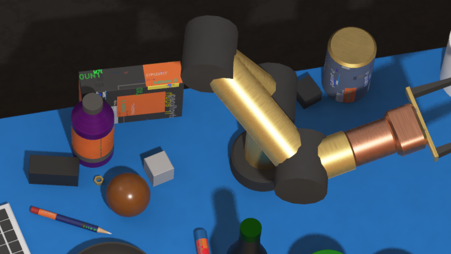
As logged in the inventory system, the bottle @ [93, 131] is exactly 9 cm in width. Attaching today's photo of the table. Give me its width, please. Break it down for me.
Real size ≈ 9.0 cm, as given
There's nothing to calculate: the width is 9.0 cm.
